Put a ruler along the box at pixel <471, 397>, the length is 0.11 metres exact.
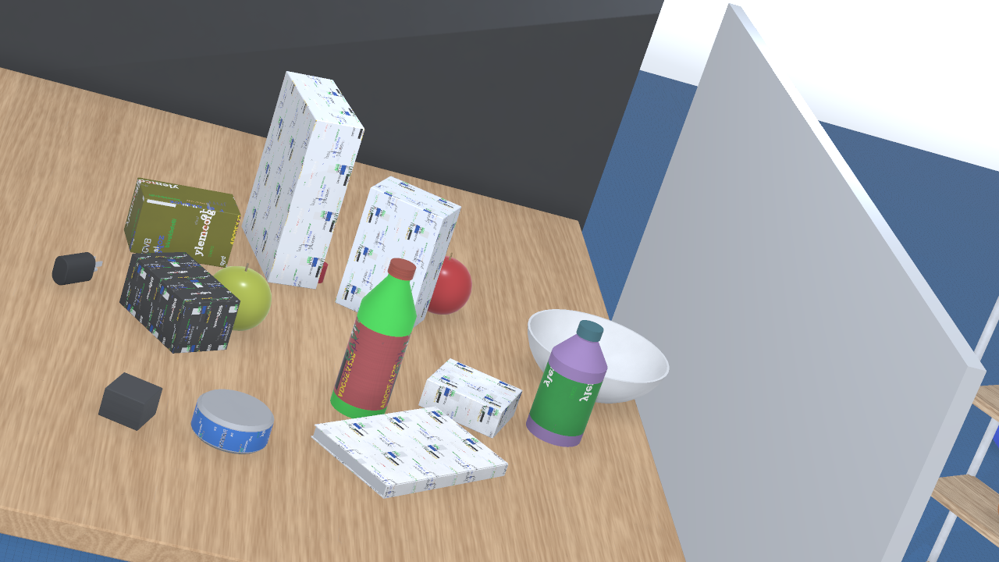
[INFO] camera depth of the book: 2.29 metres
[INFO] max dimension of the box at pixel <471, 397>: 0.11 metres
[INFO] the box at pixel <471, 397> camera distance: 2.41 metres
